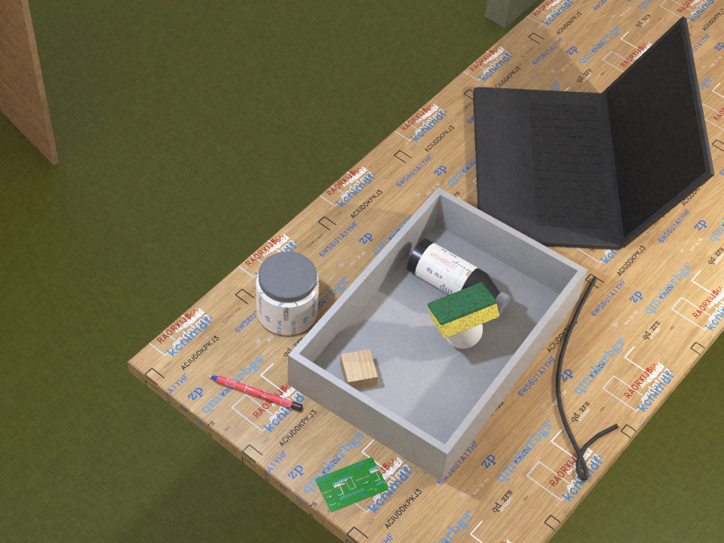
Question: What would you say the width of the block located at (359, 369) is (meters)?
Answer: approx. 0.05 m

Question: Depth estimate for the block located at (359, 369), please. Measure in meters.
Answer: approx. 1.91 m

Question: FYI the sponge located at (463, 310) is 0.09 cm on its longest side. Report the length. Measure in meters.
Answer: About 0.09 m, going by the photo. Is 0.09 cm a typo?

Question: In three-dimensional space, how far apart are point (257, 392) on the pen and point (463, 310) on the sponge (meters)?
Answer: approx. 0.31 m

